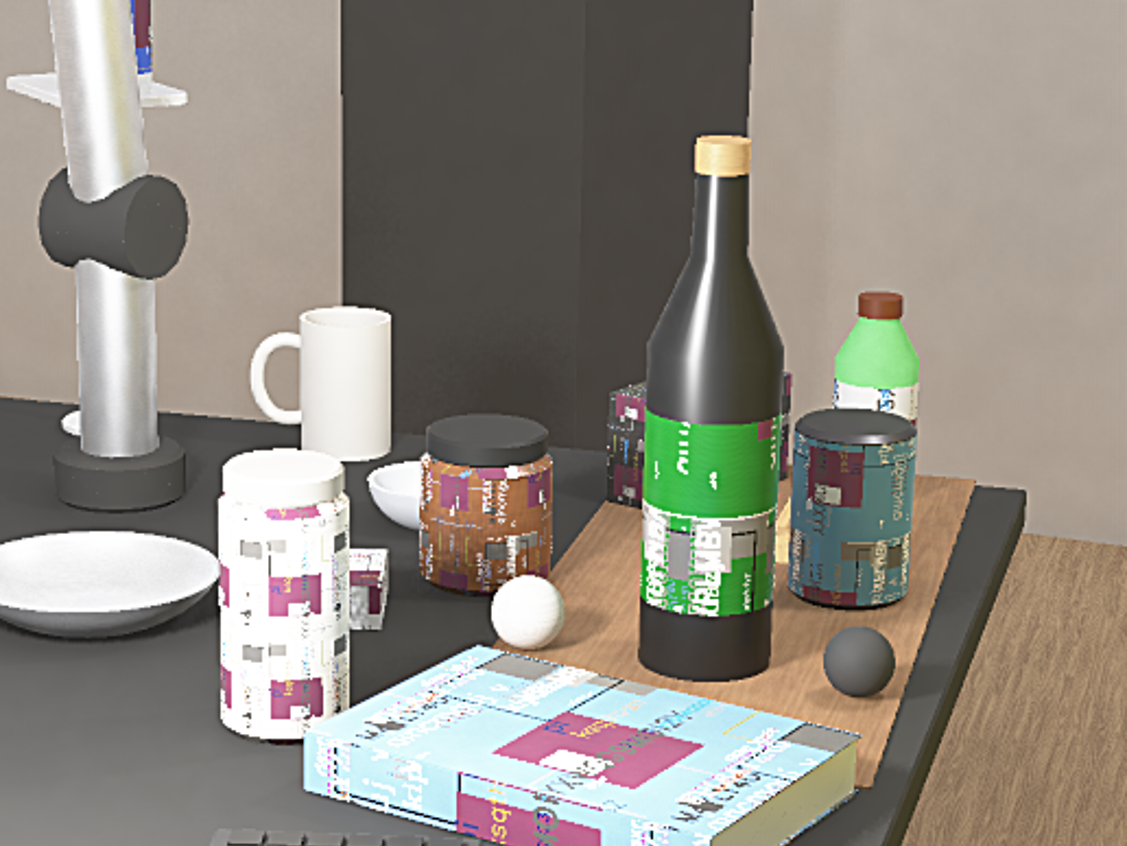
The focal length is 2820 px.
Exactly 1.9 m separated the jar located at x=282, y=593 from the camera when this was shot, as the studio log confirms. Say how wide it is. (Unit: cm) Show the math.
Depth = 190.0 cm (given)
Opposite edges: (221, 597), (348, 597)
Span in pixels = 348 - 221 = 127 px
Physical span = depth · span in pixels / focal length = 190.0 · 127 / 2820 = 8.6 cm
